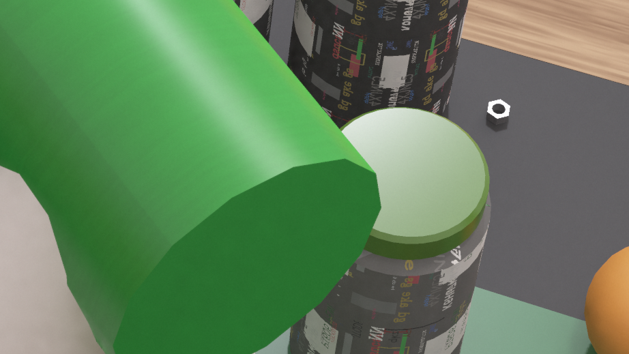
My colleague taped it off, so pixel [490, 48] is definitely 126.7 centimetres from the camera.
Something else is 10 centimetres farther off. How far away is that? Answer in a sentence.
That comes to 136.7 centimetres.
